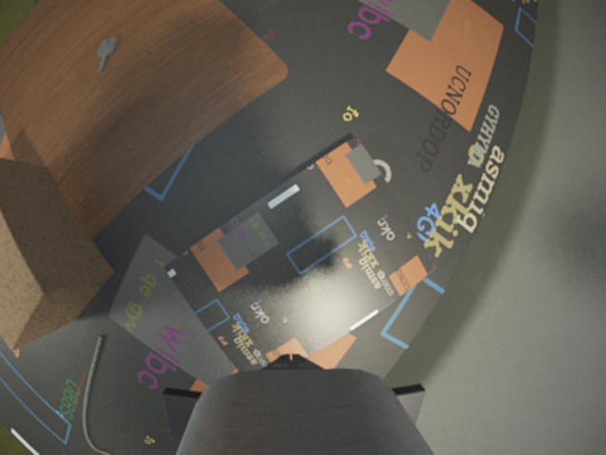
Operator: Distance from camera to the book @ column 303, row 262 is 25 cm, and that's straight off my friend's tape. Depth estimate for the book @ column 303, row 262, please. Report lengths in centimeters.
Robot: 25
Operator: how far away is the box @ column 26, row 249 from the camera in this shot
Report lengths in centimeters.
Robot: 15
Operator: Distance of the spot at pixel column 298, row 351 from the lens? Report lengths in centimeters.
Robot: 25
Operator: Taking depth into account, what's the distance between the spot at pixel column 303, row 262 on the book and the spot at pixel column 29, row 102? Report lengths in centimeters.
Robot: 42
